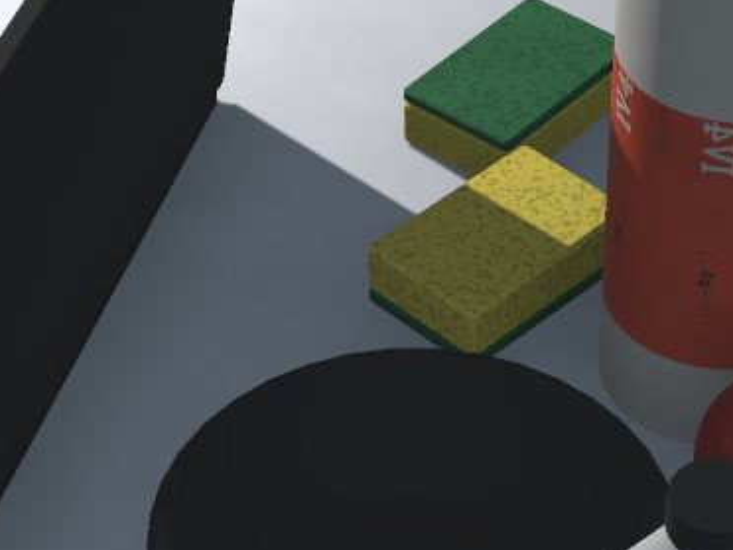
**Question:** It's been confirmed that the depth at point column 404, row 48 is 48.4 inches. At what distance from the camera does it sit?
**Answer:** 48.4 inches

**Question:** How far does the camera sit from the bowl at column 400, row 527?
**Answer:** Around 39.7 inches

